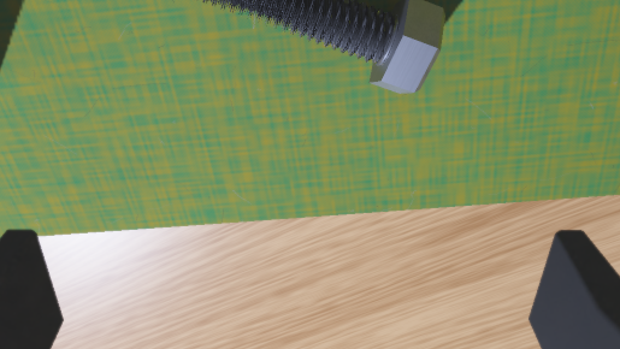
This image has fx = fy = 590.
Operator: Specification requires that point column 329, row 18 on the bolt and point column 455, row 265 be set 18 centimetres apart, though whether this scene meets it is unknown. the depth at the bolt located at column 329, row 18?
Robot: 20.1 centimetres
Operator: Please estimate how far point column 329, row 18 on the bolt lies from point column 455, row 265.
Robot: 15.5 centimetres
